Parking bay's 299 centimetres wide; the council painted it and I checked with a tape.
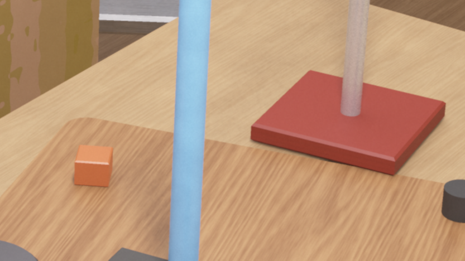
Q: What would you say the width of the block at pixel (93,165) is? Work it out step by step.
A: Distance from the camera ≈ 148.6 cm
Opposite edges: (75, 164), (112, 167)
Size in pixels = √((112 − 75)² + (167 − 164)²) = 37 px
Focal length ≈ 2120 px
Physical size = distance from the camera × size in pixels ÷ focal length = 148.6 × 37 ÷ 2120 = 2.6 cm
